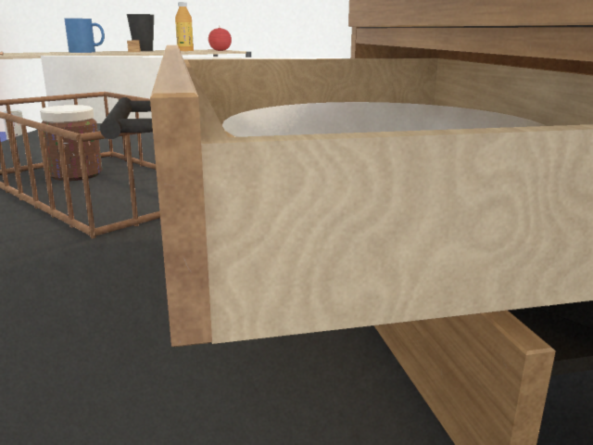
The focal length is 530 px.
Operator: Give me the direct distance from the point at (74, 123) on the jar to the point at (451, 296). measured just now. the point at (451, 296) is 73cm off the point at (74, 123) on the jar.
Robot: 73cm
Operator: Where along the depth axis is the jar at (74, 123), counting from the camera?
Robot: 78.9cm
